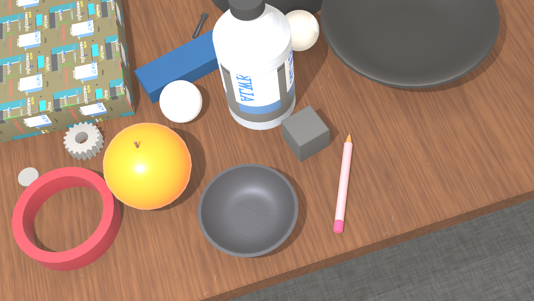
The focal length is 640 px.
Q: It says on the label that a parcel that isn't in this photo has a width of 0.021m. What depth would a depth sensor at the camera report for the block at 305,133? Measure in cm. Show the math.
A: True size ≈ 4.2 cm
Endpoints: (287, 143), (323, 122)
Size in the image = √((323 - 287)² + (143 - 122)²) = 42 px
Depth = focal length · true size / size in the image = 640 · 4.2 / 42 = 64.0 cm
